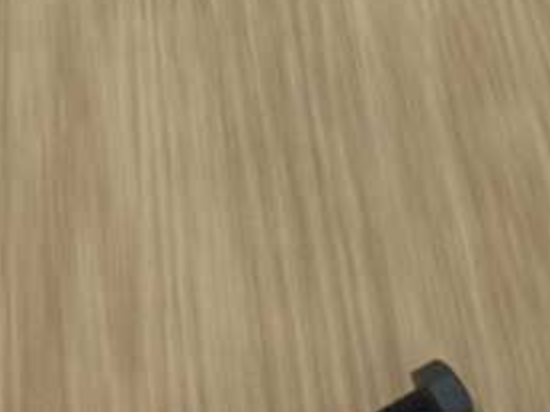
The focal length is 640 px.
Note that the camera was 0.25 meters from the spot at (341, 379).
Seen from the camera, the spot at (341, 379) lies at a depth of 0.25 meters.
